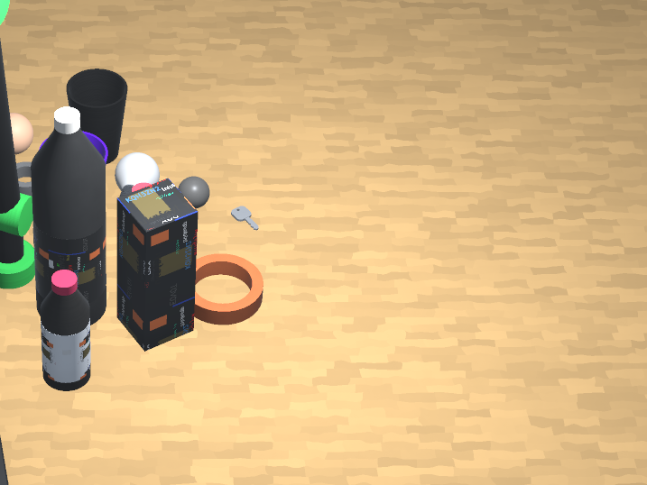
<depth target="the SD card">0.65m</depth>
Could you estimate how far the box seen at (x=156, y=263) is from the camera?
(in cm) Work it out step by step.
Actual size ≈ 9.7 cm
Opposite edges: (116, 265), (195, 265)
Apparent size = 195 - 116 = 79 px
Focal length ≈ 2040 px
Depth = focal length × actual size / apparent size = 2040 × 9.7 / 79 = 250.5 cm
